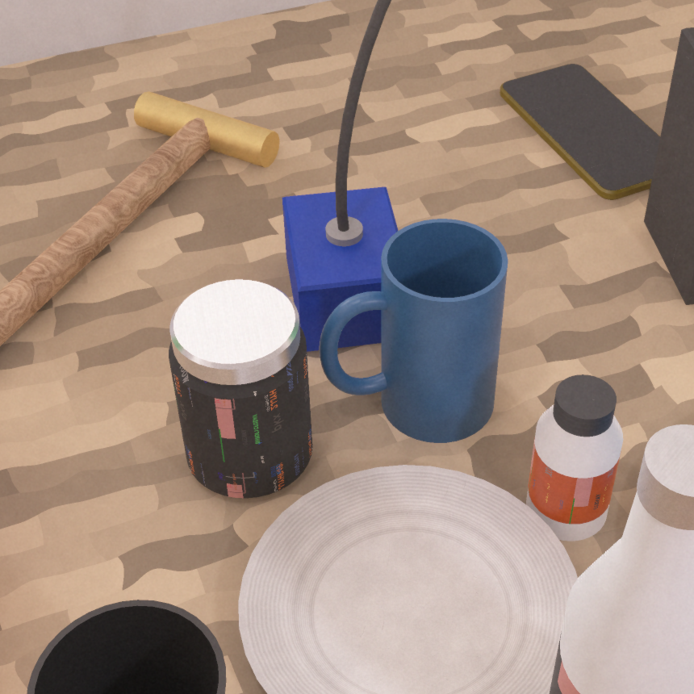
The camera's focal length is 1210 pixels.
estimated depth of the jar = 601 millimetres
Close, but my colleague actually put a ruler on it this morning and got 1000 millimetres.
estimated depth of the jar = 1000 millimetres
